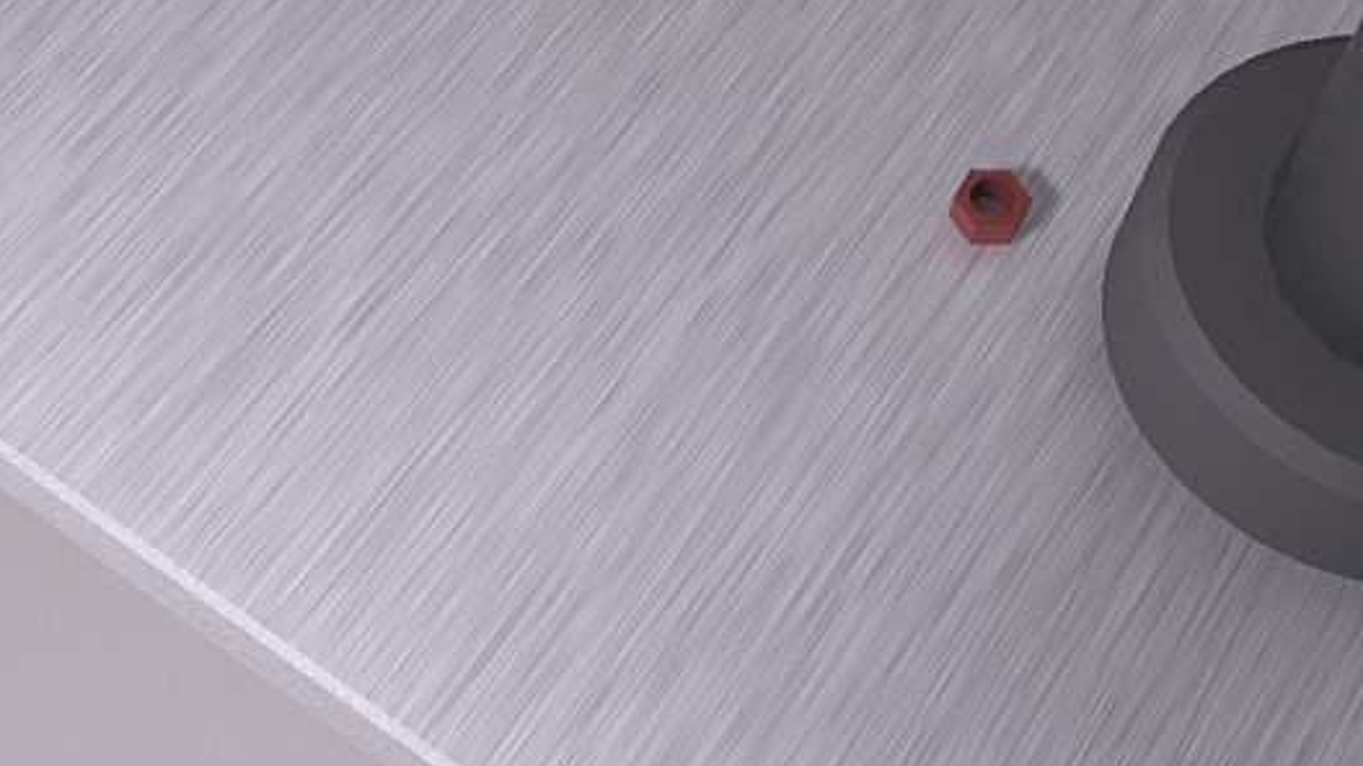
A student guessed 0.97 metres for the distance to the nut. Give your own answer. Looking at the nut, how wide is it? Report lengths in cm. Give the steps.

Depth ≈ 38.7 cm
Opposite edges: (958, 189), (1018, 224)
Apparent span = sqrt((1018 - 958)^2 + (224 - 189)^2) = 69 px
Focal length ≈ 2060 px
Actual span = depth * apparent span / focal length = 38.7 * 69 / 2060 = 1.3 cm
